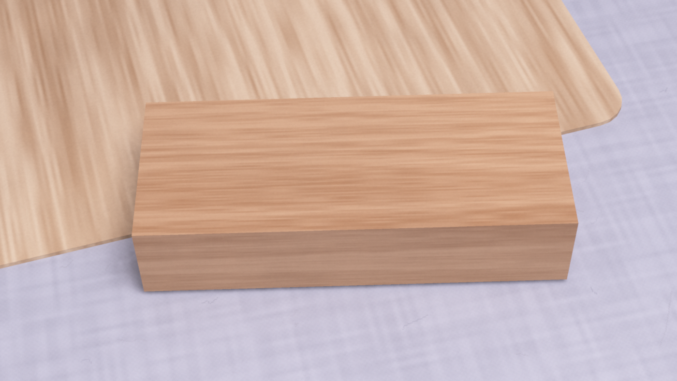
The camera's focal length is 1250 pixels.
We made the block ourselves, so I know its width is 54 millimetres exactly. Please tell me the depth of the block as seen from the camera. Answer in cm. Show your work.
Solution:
Physical span = 5.4 cm (given)
Opposite edges: (351, 97), (356, 285)
Span in pixels = √((356 - 351)² + (285 - 97)²) = 188 px
Depth = focal length × physical span / span in pixels = 1250 × 5.4 / 188 = 35.9 cm
